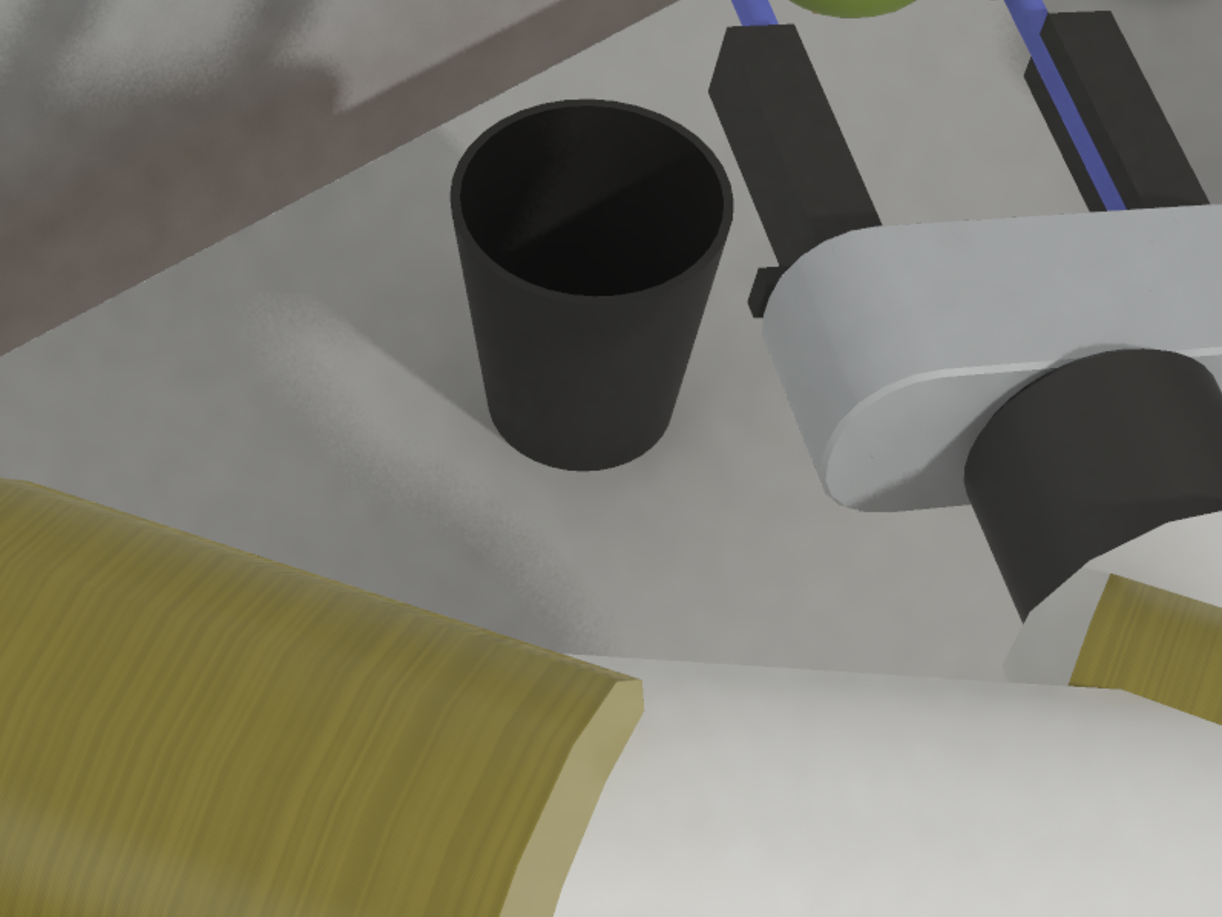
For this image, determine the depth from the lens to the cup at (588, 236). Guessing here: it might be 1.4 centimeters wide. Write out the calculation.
True span ≈ 7.6 cm
Edge pixels: (457, 244), (700, 319)
Span in pixels = √((700 - 457)² + (319 - 244)²) = 254 px
Focal length ≈ 3430 px
Depth = focal length · true span / span in pixels = 3430 · 7.6 / 254 = 102.6 cm
